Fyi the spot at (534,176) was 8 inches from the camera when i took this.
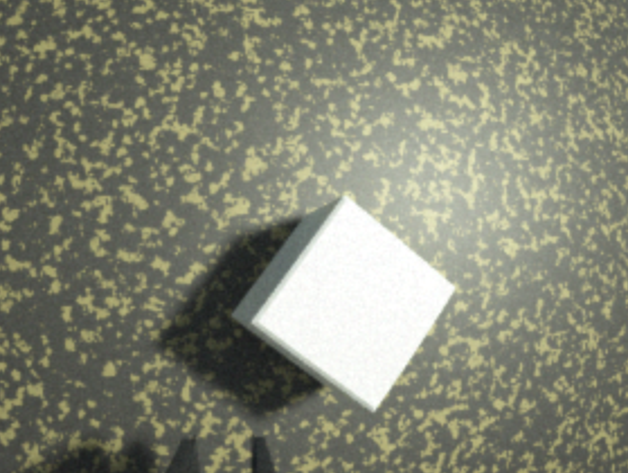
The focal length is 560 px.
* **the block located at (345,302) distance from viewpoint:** 5 inches
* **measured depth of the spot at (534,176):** 8 inches
